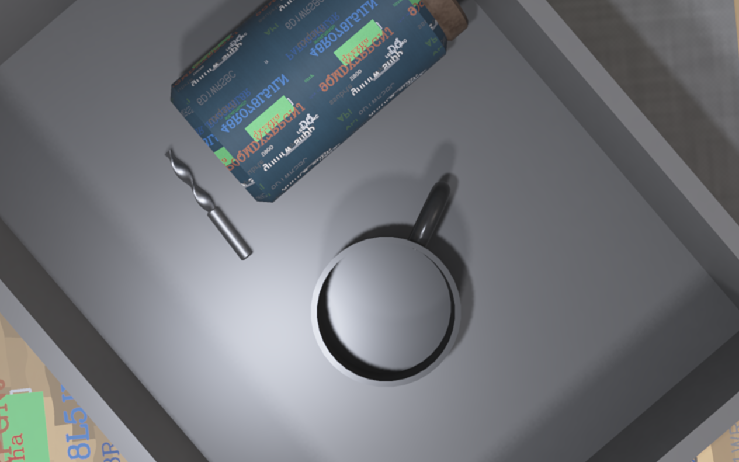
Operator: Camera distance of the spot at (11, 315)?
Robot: 45.2 inches.
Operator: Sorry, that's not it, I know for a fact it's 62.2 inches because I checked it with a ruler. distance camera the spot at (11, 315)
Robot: 62.2 inches.
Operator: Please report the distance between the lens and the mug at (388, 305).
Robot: 71 inches.
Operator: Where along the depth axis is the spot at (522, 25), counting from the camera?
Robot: 65.3 inches.
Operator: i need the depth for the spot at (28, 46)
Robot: 71.2 inches.
